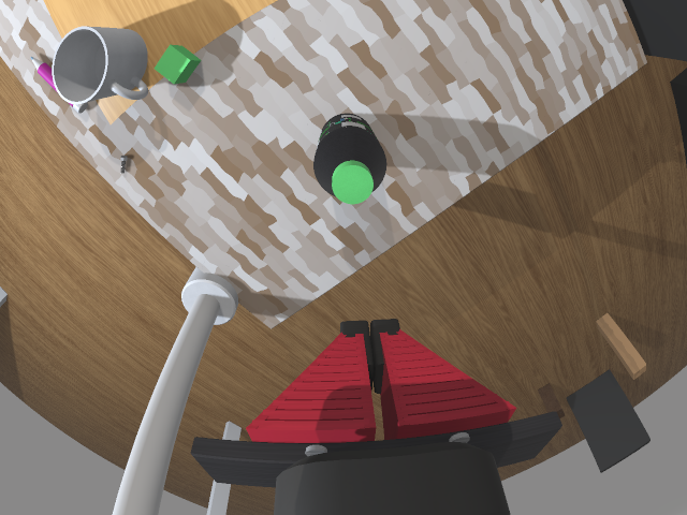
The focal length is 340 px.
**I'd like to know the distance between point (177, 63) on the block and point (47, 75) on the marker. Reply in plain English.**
Straight-line distance, point (177, 63) on the block to point (47, 75) on the marker: 22.7 centimeters.

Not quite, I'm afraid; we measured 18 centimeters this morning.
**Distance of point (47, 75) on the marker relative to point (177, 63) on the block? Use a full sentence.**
The direct distance between point (177, 63) on the block and point (47, 75) on the marker works out to 18 centimeters.

